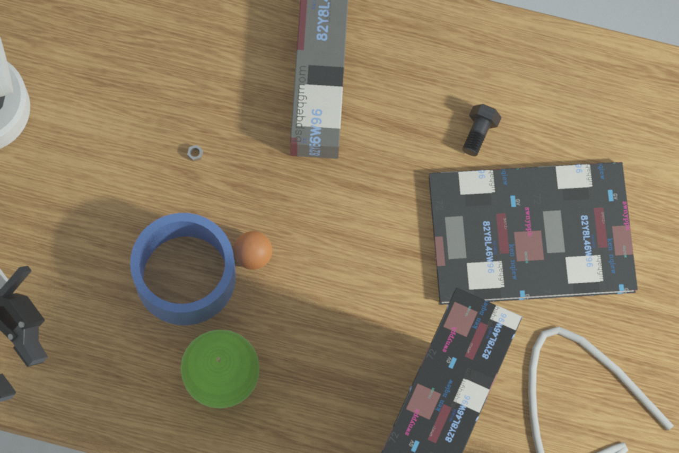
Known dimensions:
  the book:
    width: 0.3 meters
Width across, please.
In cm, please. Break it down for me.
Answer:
True size ≈ 30.0 cm (your figure)
Answer: 30.0 cm
